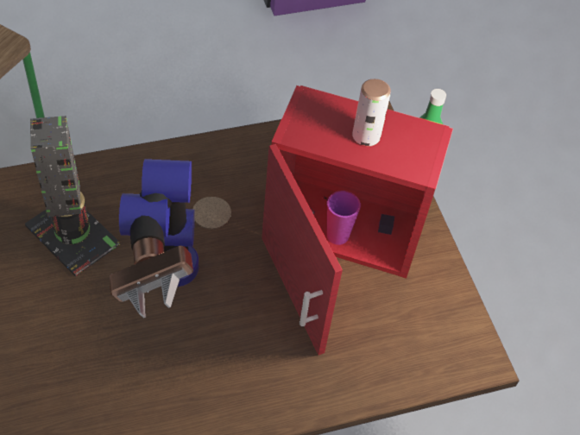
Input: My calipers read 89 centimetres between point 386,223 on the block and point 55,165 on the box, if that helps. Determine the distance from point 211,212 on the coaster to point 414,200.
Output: Approx. 56 centimetres.
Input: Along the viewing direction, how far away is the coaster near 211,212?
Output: Approx. 255 centimetres.
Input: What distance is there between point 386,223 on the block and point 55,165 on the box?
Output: 89 centimetres.
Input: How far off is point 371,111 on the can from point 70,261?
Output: Approx. 90 centimetres.
